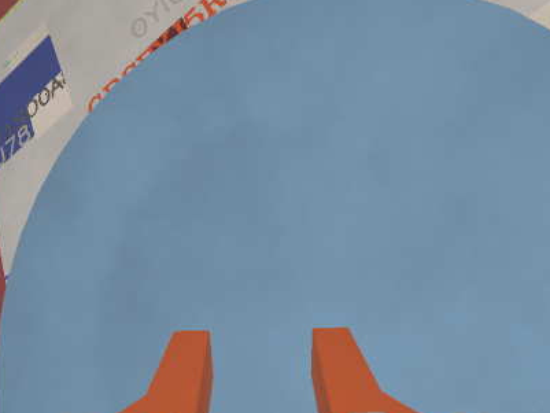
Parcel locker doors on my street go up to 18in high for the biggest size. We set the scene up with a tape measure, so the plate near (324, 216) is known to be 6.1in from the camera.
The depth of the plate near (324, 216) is 6.1in.
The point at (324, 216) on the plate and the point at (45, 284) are 5.6in apart.
